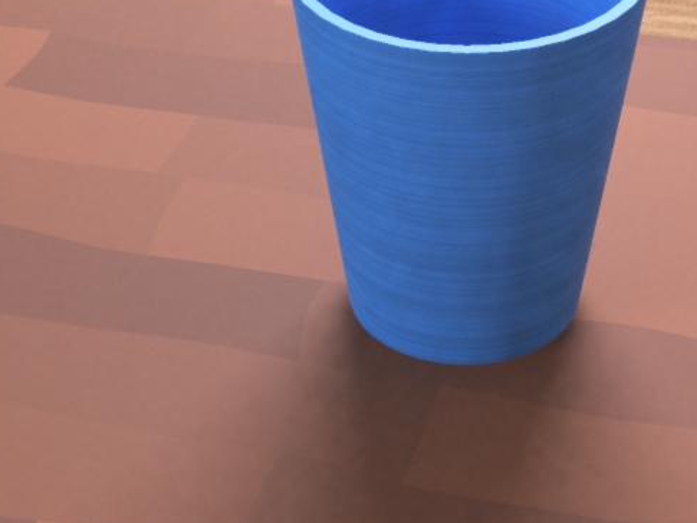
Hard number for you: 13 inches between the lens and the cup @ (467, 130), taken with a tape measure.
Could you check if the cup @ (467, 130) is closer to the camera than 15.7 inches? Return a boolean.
True
